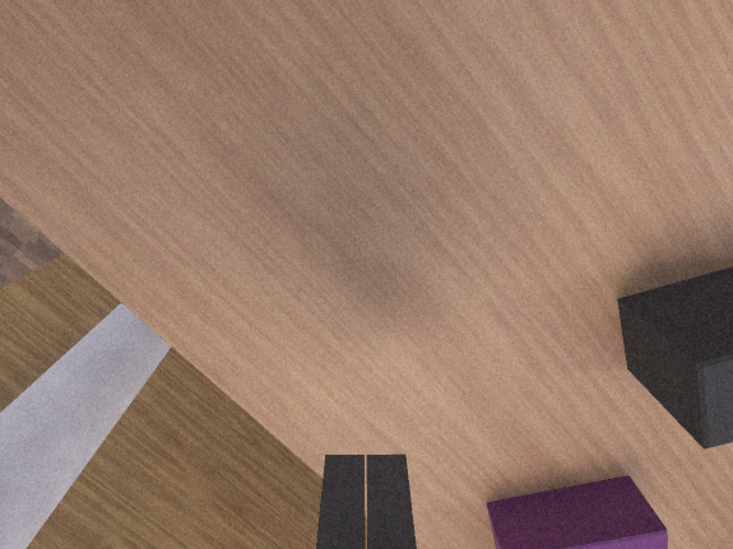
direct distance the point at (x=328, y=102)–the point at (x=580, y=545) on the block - 0.197 m
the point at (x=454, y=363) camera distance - 0.196 m
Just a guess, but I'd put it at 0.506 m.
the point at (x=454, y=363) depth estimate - 0.196 m
